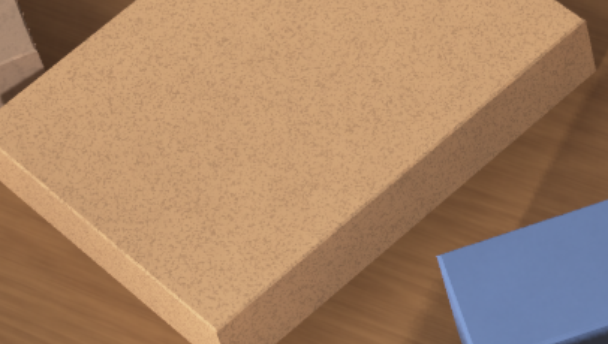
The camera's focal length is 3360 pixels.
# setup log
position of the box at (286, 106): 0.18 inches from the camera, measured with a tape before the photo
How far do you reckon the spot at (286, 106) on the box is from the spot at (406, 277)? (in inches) 2.9 inches.
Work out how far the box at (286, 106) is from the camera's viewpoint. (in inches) It looks closer to 45.6 inches, so I'd double-check that 0.18 inches.
